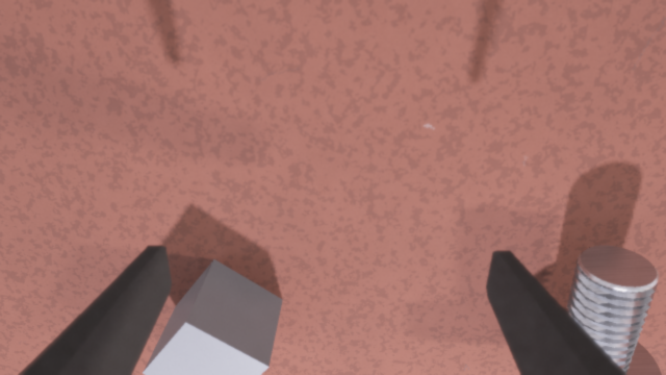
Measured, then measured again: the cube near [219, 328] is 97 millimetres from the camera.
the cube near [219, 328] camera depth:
97 millimetres
